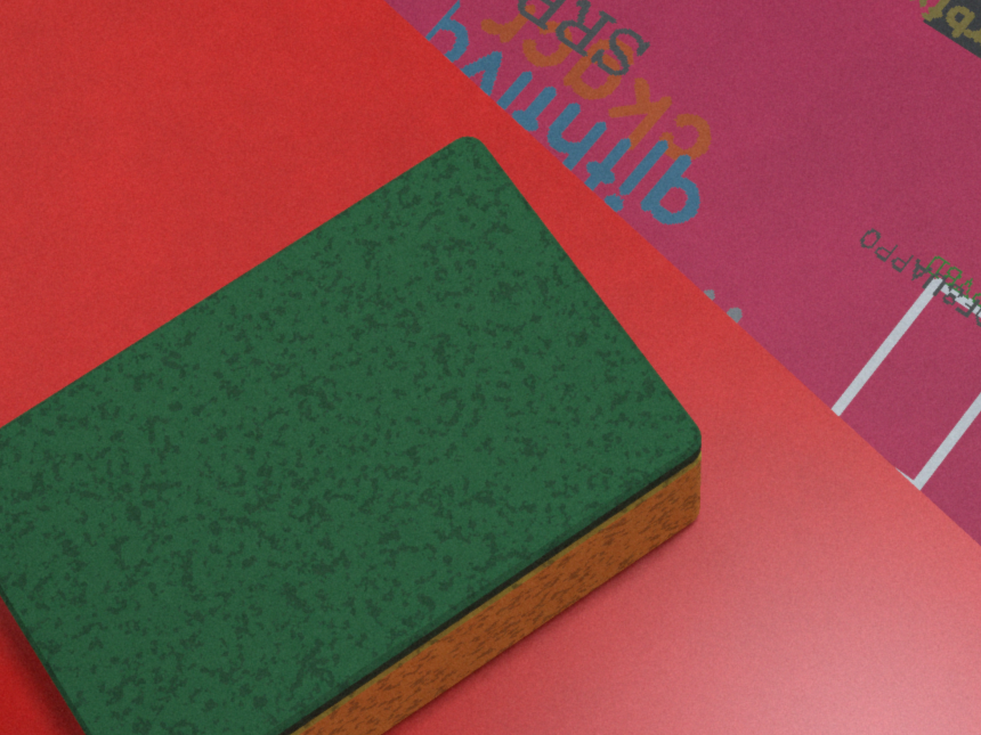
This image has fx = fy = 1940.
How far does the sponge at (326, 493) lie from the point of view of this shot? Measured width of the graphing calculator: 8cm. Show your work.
Real size ≈ 10.4 cm
Endpoints: (49, 674), (614, 316)
Size in pixels = sqrt((614 - 49)^2 + (674 - 316)^2) = 669 px
Distance = focal length * real size / size in pixels = 1940 * 10.4 / 669 = 30.2 cm
